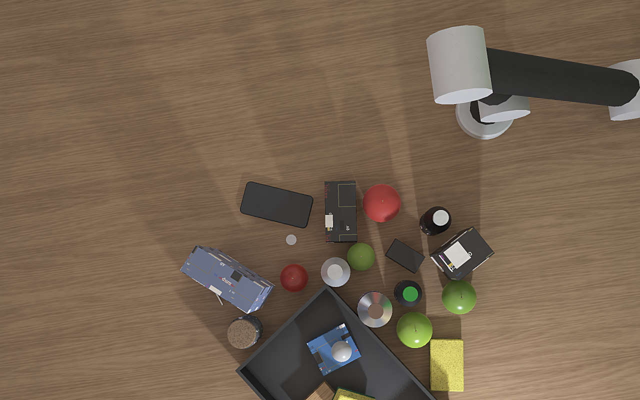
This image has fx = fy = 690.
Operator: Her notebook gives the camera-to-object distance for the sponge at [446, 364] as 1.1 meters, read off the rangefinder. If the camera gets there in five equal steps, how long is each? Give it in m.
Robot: 0.22 meters
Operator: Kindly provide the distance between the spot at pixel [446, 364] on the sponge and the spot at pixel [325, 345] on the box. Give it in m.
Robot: 0.19 meters
